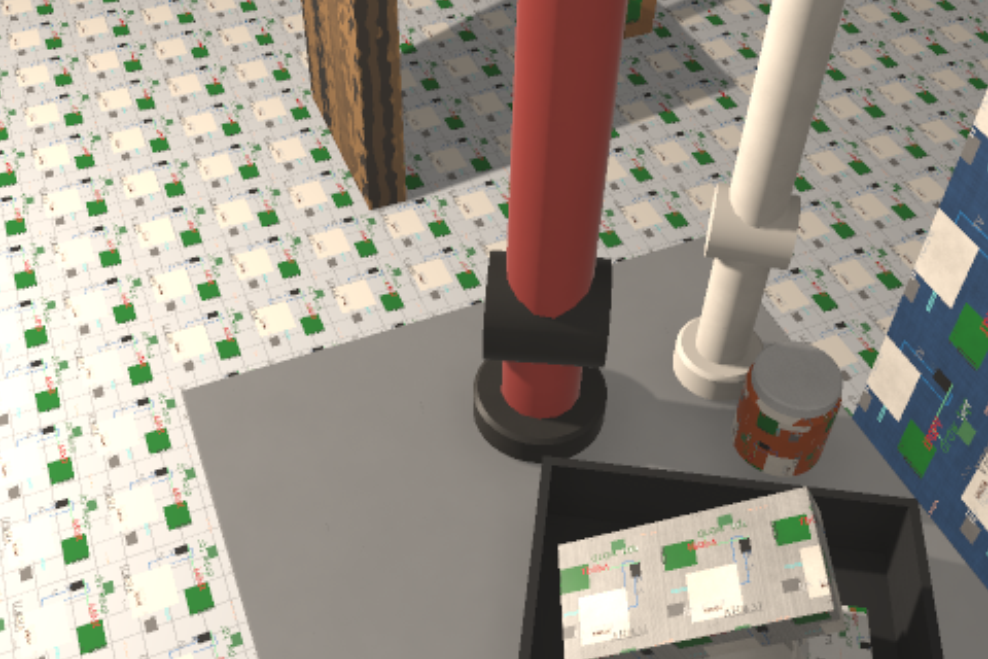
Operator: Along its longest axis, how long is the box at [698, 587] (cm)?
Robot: 19.2cm
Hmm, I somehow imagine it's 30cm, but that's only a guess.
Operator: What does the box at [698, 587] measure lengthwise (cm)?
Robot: 19.2cm
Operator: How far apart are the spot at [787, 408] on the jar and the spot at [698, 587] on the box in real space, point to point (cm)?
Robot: 20.5cm
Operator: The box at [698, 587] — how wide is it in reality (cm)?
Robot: 9.6cm
